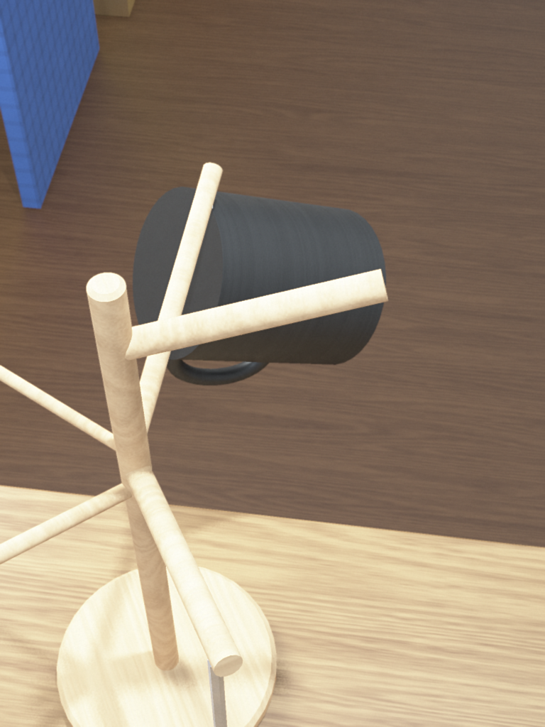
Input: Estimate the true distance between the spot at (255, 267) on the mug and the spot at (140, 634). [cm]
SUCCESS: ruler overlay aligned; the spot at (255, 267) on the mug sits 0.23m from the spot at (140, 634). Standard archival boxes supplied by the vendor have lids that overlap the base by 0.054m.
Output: 23 centimeters.
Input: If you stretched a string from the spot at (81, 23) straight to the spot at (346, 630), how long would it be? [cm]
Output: 159.3 centimeters.
